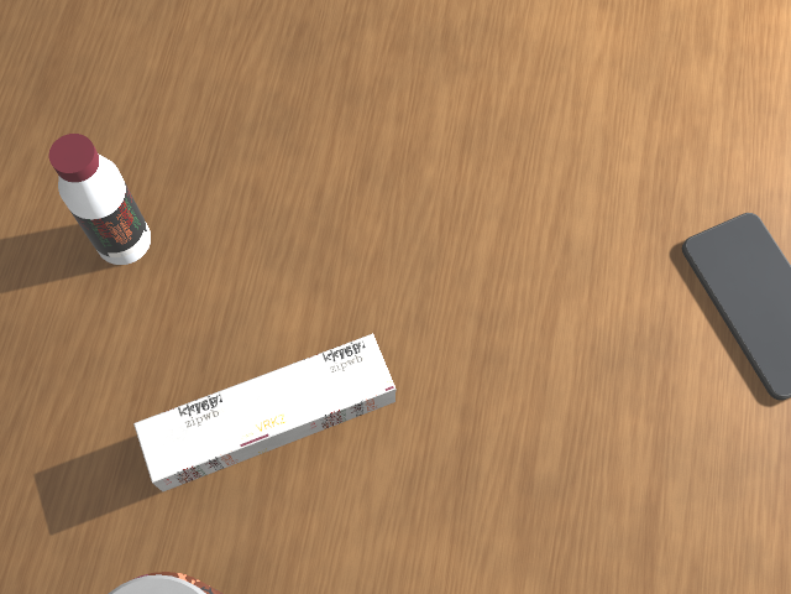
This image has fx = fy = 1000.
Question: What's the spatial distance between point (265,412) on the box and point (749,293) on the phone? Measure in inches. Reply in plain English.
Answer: In the real scene, point (265,412) on the box and point (749,293) on the phone are separated by 14.9in, point to point.

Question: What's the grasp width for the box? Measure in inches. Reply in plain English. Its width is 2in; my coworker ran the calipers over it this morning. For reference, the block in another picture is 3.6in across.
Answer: The true width of the box is 2in.

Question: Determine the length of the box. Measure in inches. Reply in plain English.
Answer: The longest visible dimension of the box is 7in.

